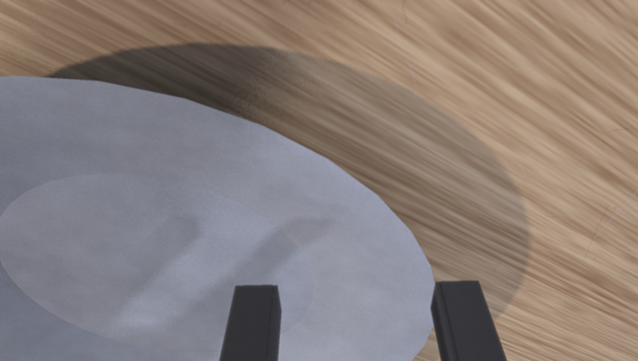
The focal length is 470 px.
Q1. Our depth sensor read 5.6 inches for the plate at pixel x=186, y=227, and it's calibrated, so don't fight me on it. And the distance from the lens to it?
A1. 5.6 inches.

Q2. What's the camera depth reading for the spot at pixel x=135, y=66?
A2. About 4.2 inches.

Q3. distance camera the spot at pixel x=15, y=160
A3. About 4.7 inches.

